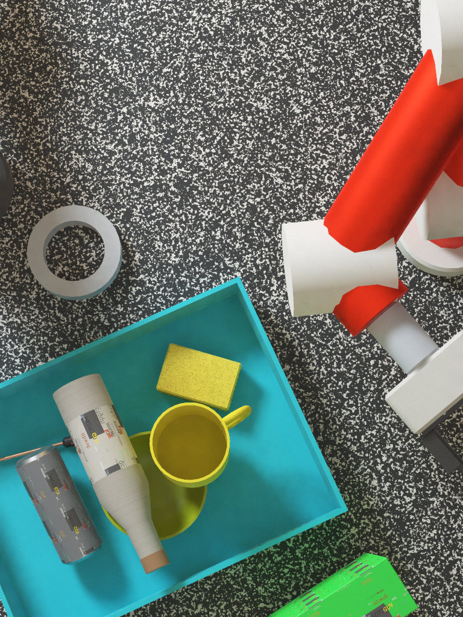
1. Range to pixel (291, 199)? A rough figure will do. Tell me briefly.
In camera coordinates, pixel (291, 199) has a depth of 1.6 m.
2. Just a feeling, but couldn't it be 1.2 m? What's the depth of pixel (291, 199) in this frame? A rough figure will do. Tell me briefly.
Along the camera's viewing axis, pixel (291, 199) is 1.6 m out.
